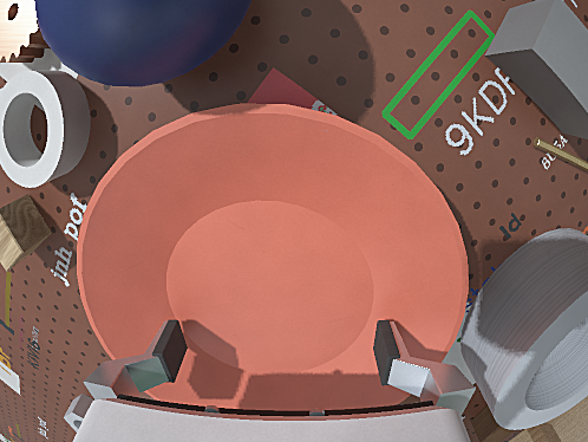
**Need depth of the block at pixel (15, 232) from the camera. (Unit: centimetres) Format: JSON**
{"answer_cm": 11.3}

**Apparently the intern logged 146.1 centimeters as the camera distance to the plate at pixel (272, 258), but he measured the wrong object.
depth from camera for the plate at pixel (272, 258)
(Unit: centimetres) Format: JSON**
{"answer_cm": 13.4}

